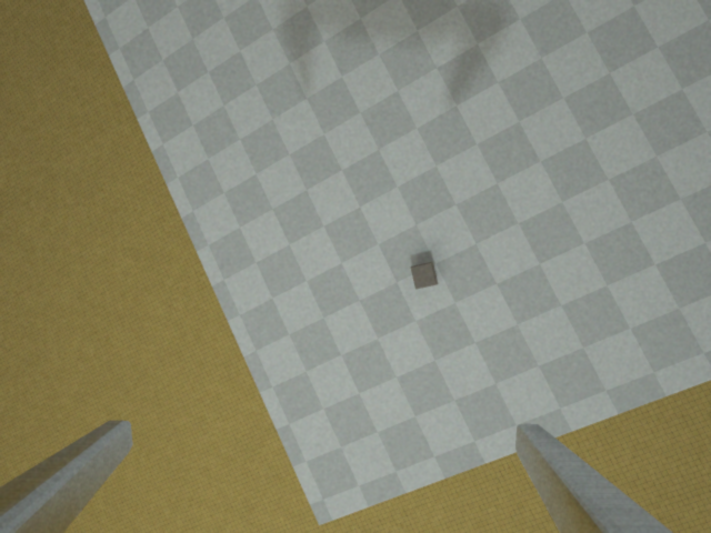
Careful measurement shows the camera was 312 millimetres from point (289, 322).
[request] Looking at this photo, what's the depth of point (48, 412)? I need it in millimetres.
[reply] 1082
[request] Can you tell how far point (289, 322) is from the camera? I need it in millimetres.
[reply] 312
